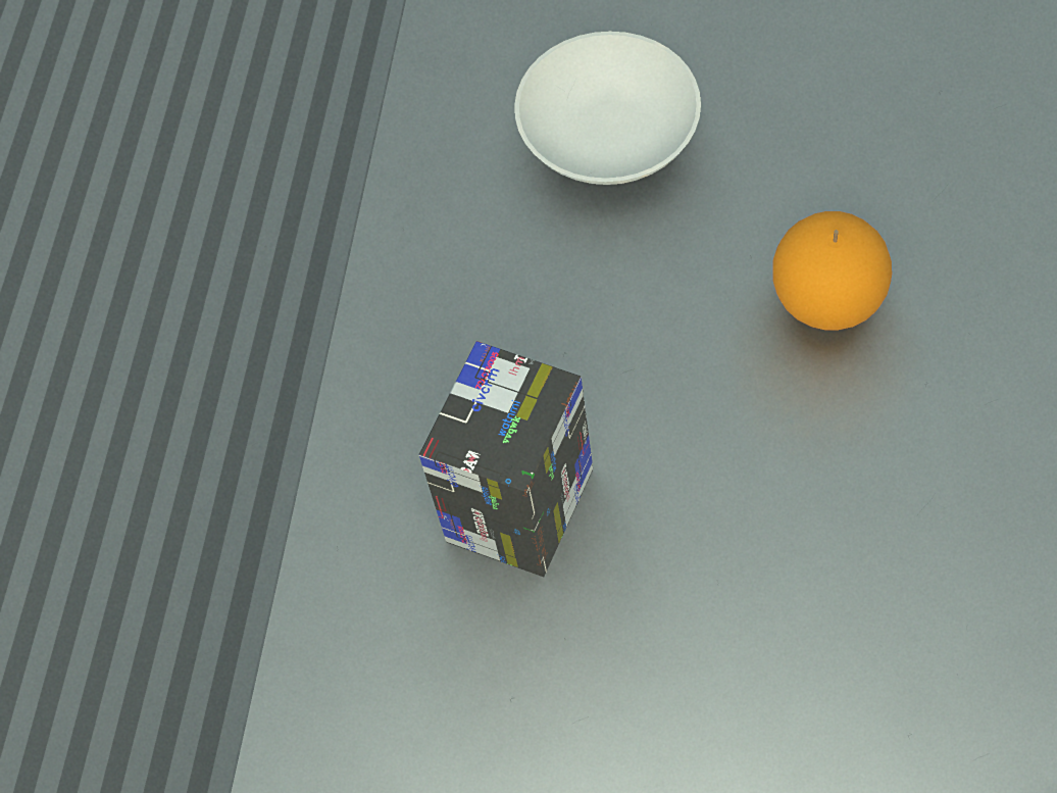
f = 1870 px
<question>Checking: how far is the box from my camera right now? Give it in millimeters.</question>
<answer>1012 mm.</answer>
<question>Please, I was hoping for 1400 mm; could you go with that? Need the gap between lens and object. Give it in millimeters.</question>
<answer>1012 mm.</answer>
